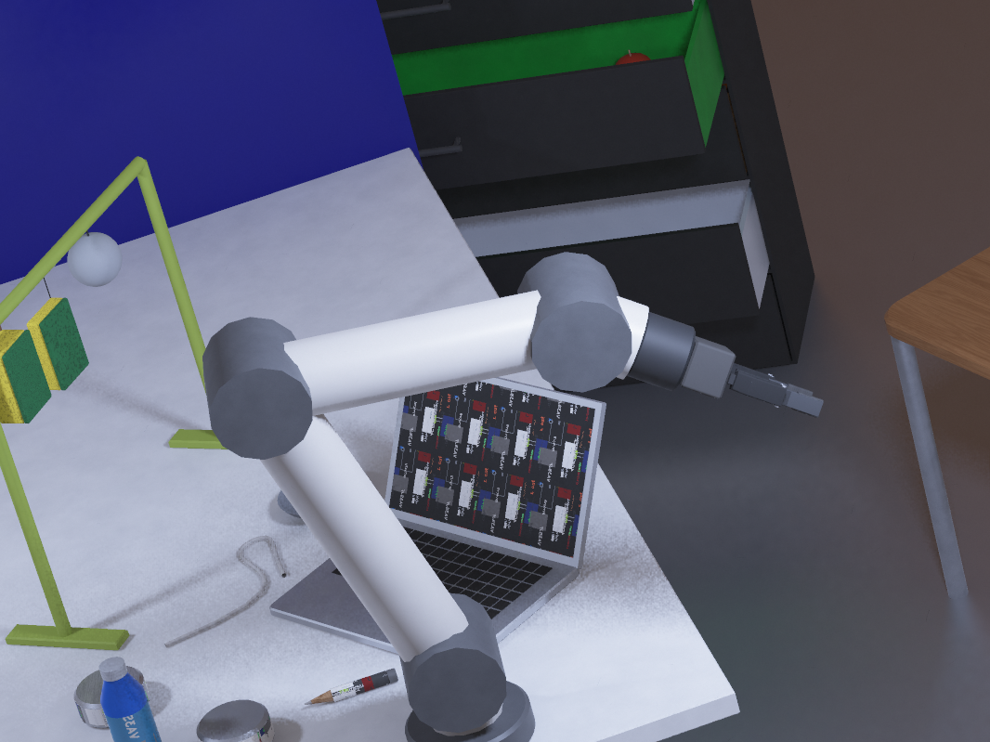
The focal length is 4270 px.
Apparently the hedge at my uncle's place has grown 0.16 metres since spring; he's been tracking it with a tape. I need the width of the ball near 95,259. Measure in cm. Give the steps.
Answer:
Distance from the camera ≈ 518.2 cm
Edges: (76, 243), (114, 277)
Size in the image = √((114 - 76)² + (277 - 243)²) = 51 px
Actual size = distance from the camera · size in the image / focal length = 518.2 · 51 / 4270 = 6.2 cm
